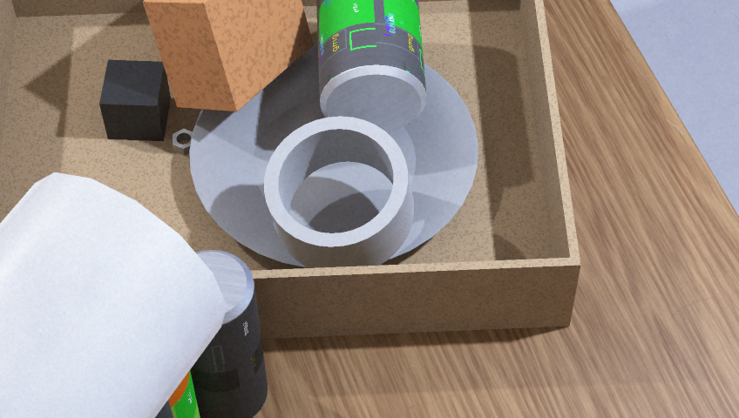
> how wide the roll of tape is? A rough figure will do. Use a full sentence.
Width-wise, the roll of tape comes in at 10 centimeters.
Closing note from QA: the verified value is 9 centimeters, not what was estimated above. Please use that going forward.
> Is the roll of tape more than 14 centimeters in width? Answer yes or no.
No.
